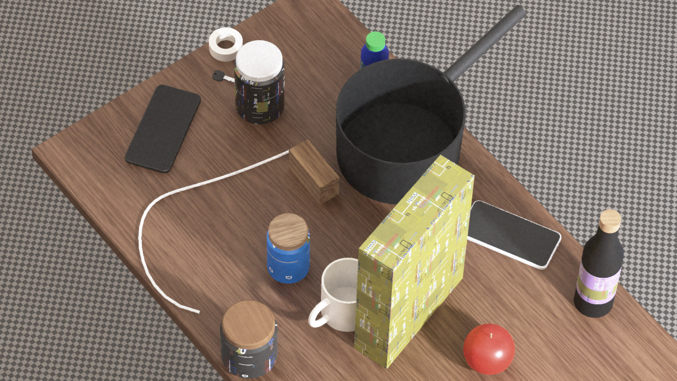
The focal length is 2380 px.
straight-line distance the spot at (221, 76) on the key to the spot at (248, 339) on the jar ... 0.55 m.
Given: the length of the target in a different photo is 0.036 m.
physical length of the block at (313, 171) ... 0.1 m.
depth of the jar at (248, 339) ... 3.44 m.
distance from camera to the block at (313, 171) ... 3.67 m.
